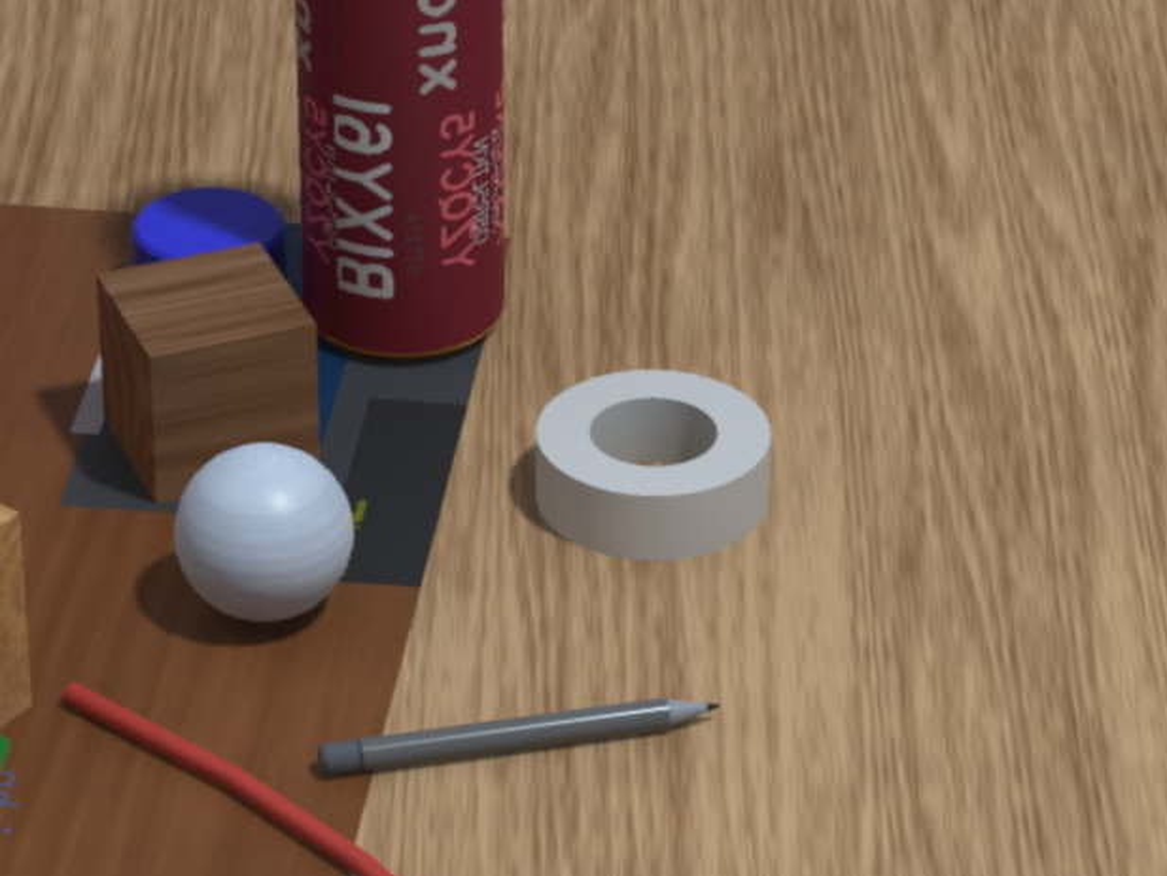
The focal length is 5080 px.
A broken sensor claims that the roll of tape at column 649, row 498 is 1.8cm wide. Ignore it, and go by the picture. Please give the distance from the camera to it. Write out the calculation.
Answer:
Actual span ~ 5.8 cm
Edge pixels: (536, 465), (768, 465)
Span in the image = 768 - 536 = 232 px
Distance from the camera = focal length * actual span / span in the image = 5080 * 5.8 / 232 = 127.0 cm
